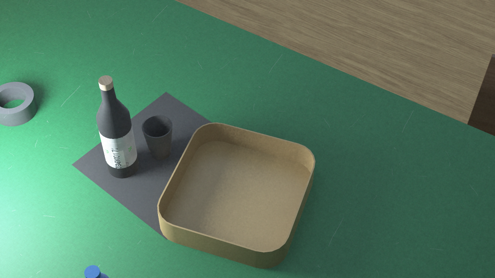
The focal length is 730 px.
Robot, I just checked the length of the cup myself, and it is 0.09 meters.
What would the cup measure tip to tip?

It's 0.09 meters long.

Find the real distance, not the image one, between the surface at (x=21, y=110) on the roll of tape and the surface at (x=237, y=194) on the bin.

0.48 meters

